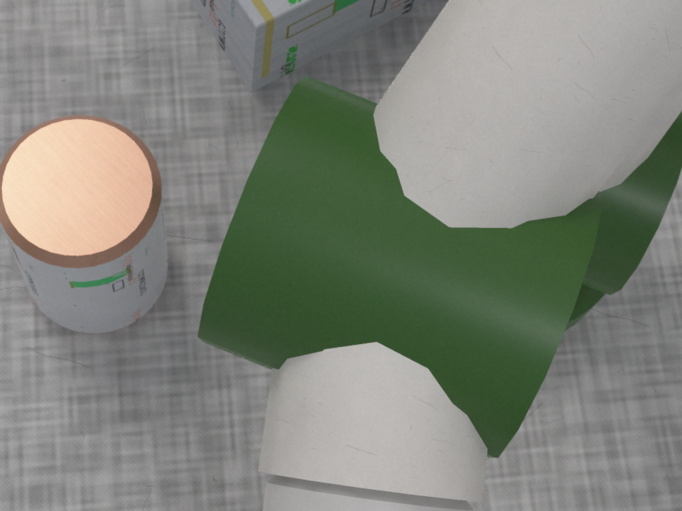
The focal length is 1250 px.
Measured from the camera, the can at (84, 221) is 21.5 in away.
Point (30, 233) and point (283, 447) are 8.5 in apart.
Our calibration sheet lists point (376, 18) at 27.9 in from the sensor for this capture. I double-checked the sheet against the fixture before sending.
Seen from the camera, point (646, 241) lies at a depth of 21.5 in.
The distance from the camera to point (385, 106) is 14.8 in.
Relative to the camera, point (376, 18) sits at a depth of 27.9 in.
